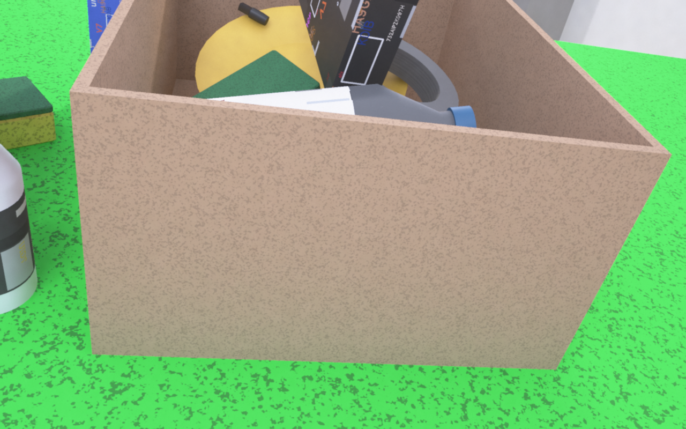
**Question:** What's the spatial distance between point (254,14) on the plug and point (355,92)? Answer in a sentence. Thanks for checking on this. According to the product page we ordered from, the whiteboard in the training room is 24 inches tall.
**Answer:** In the real scene, point (254,14) on the plug and point (355,92) are separated by 10.2 inches, point to point.

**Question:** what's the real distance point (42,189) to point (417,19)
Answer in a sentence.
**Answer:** A straight line from point (42,189) to point (417,19) would be 16.3 inches long.

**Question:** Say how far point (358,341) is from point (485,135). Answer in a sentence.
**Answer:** The direct distance between point (358,341) and point (485,135) works out to 6.1 inches.

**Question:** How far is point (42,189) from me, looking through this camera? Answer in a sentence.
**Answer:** Along the camera's viewing axis, point (42,189) is 19.4 inches out.

